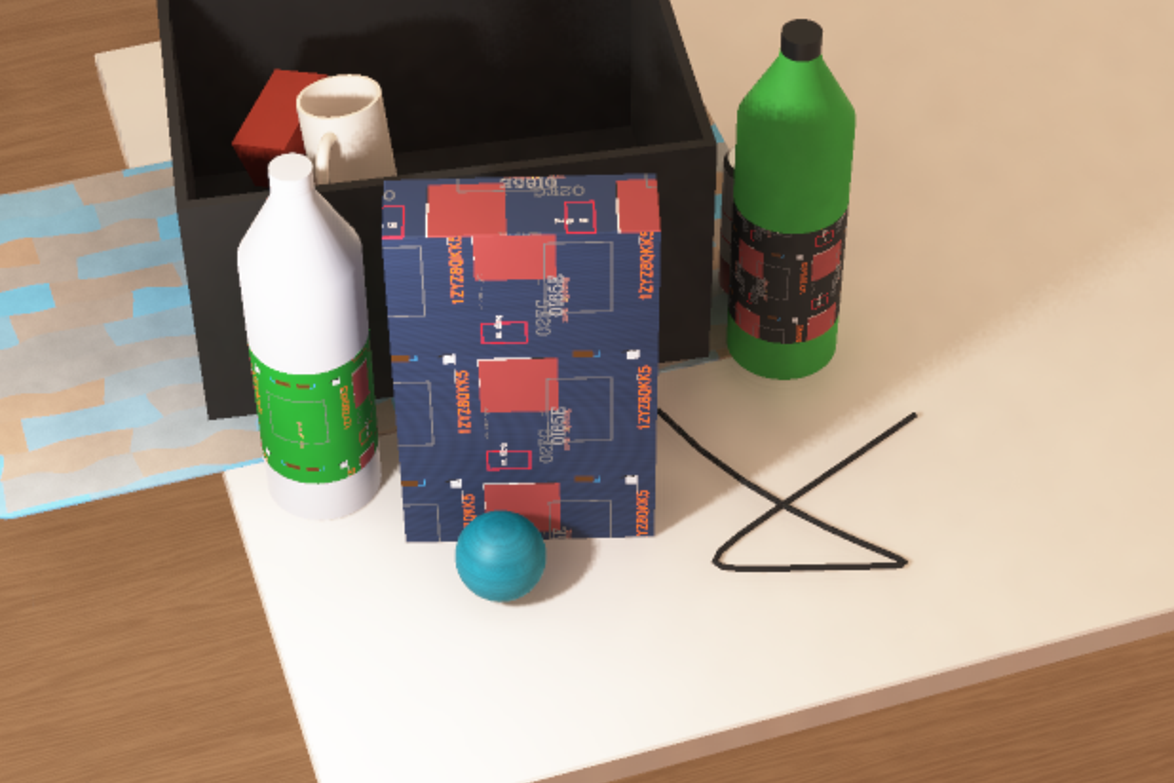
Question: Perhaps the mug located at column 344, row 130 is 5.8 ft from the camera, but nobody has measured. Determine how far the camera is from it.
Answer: That's 6.5 ft.

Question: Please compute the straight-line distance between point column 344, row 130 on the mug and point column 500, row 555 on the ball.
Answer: 1.2 ft

